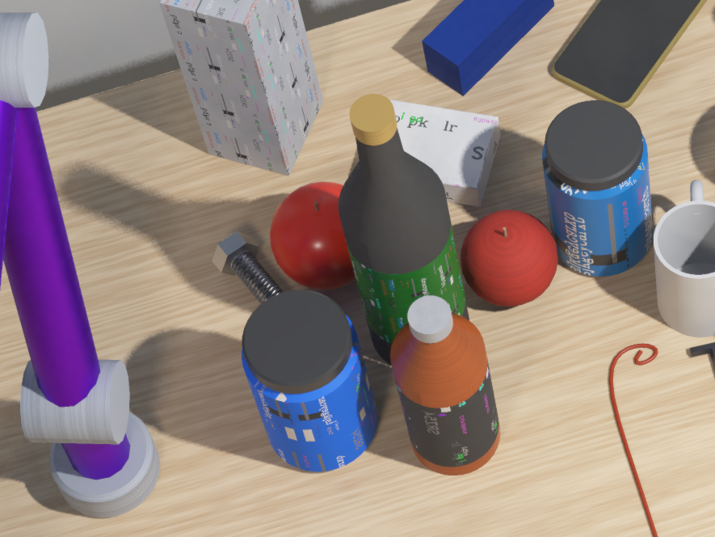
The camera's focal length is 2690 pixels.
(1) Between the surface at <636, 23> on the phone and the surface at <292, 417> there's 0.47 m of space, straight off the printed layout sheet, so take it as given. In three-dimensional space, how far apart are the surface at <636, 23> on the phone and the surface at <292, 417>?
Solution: 0.47 m
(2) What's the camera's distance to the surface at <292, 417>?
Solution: About 1.93 m
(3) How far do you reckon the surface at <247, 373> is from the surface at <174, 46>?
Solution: About 0.27 m
